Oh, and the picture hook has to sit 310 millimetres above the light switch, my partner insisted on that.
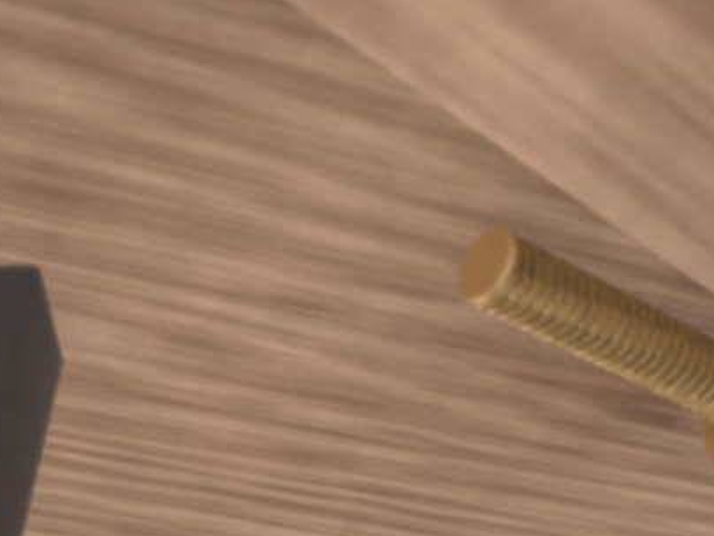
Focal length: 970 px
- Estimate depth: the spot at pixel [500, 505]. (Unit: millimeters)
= 140
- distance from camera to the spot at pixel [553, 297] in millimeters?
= 92
